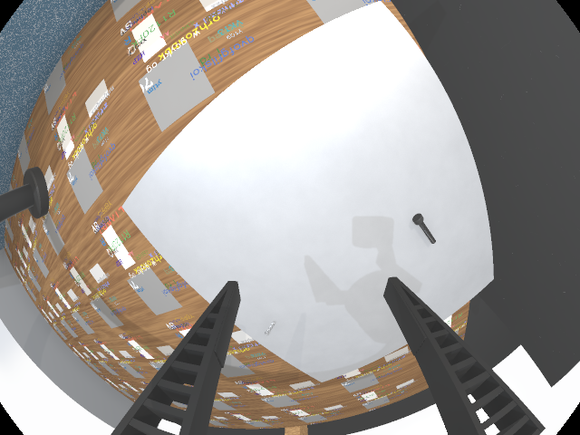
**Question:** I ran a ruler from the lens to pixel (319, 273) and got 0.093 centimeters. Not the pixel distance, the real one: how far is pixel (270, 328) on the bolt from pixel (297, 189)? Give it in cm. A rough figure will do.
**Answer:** approx. 17 centimeters

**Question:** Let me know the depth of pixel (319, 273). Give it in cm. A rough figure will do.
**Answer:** Roughly 22 centimeters. The 0.093 centimeters figure must have the wrong number or unit.

